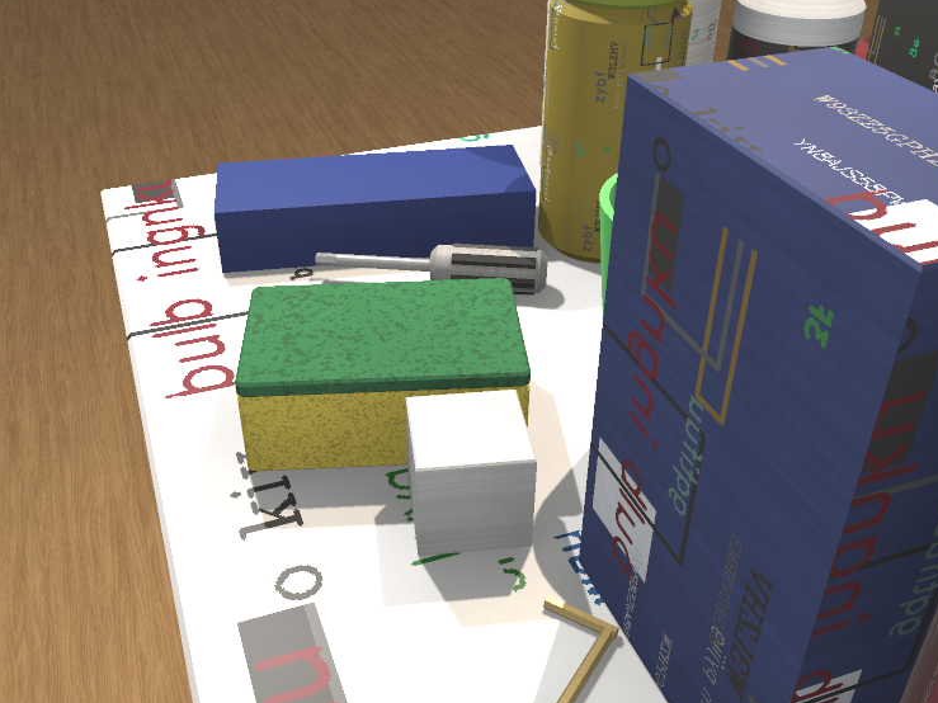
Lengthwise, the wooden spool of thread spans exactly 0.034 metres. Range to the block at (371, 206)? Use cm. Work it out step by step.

Physical size: about 14.8 cm
Edges: (215, 218), (534, 198)
Size in pixels = sqrt((534 - 215)^2 + (218 - 198)^2) = 320 px
Focal length: about 1010 px
Depth = focal length * physical size / size in pixels = 1010 * 14.8 / 320 = 46.7 cm
